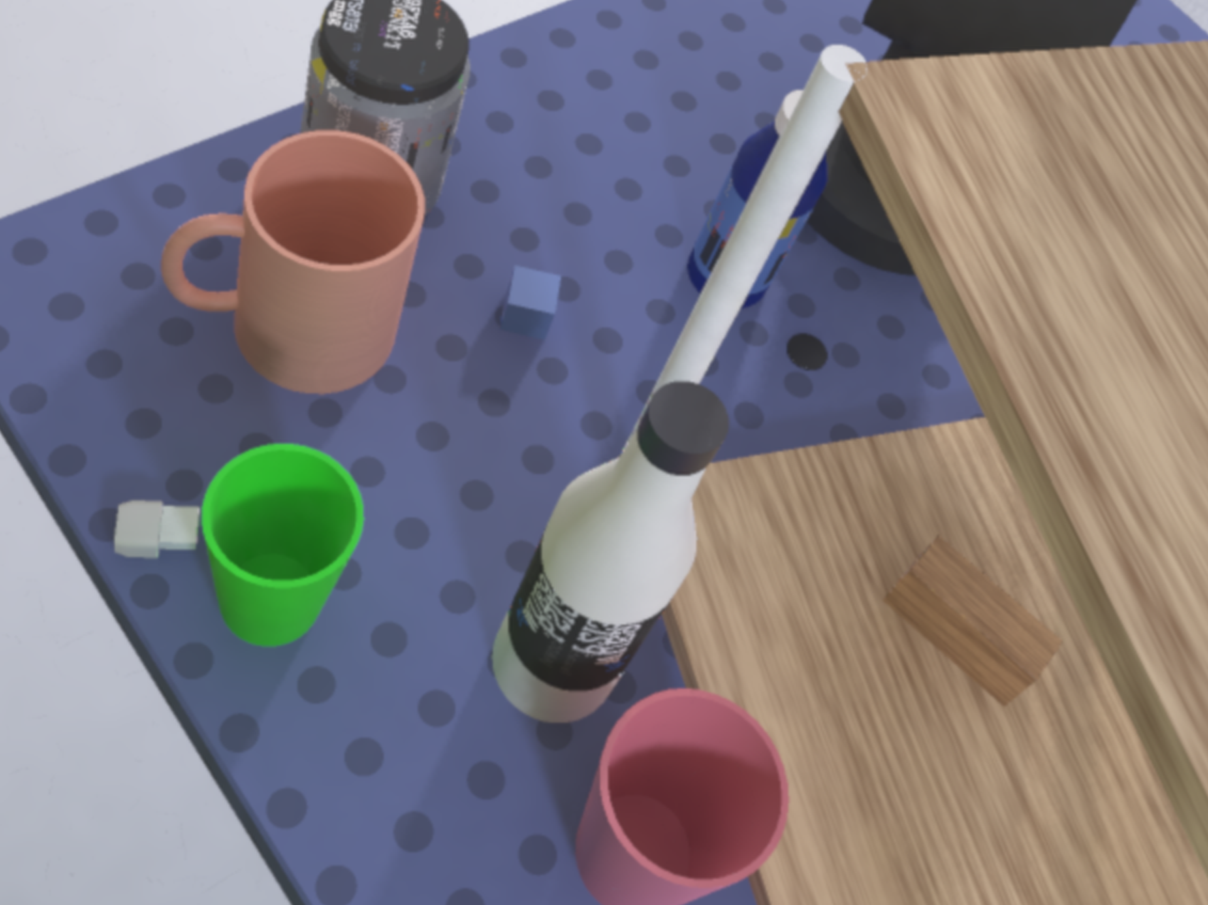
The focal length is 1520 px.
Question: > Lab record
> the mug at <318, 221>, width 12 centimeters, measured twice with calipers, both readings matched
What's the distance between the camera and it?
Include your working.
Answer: Real span ~ 12.0 cm (given)
Edges: (238, 339), (409, 167)
Span in the image = sqrt((409 - 238)**2 + (339 - 167)**2) = 243 px
Distance from the camera = focal length * real span / span in the image = 1520 * 12.0 / 243 = 75.1 cm
